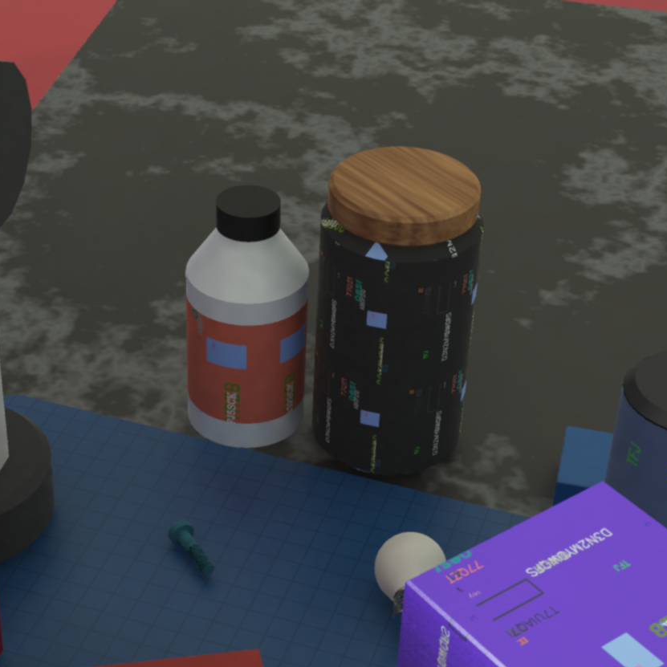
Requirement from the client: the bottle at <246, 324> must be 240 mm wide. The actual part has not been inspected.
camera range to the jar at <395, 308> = 705 mm
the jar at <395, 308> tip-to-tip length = 154 mm
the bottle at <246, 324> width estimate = 57 mm
